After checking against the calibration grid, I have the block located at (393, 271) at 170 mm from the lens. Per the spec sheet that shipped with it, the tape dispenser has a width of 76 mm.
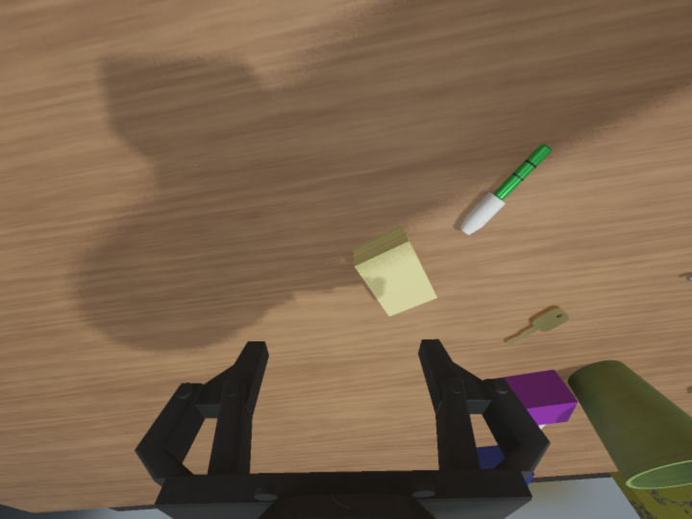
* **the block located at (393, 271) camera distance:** 170 mm.
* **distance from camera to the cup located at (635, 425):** 226 mm.
